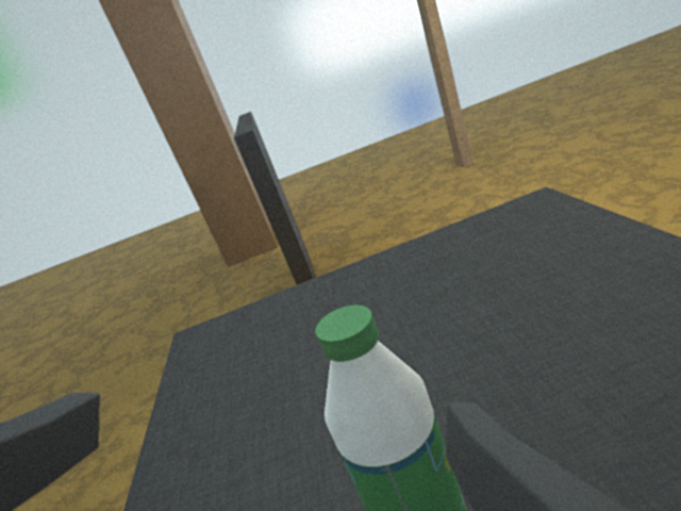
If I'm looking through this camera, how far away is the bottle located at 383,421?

23.6 centimeters

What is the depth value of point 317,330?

24.3 centimeters

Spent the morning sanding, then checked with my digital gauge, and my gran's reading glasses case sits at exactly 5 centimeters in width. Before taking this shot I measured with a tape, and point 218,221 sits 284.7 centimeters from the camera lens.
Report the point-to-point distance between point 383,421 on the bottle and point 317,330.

5.5 centimeters

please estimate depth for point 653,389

35.4 centimeters

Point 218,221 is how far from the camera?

284.7 centimeters

